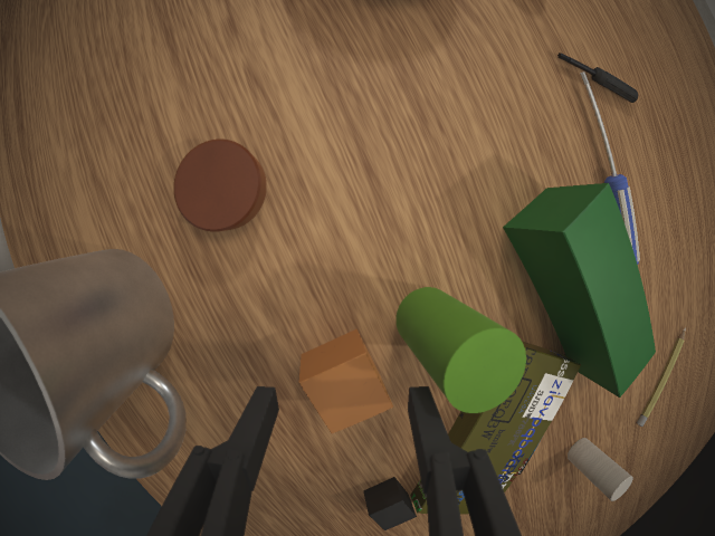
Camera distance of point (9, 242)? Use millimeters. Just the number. 149
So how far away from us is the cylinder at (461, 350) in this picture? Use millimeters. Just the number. 116
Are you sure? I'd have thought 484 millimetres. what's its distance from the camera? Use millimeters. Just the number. 116
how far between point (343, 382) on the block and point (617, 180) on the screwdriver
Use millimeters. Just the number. 238
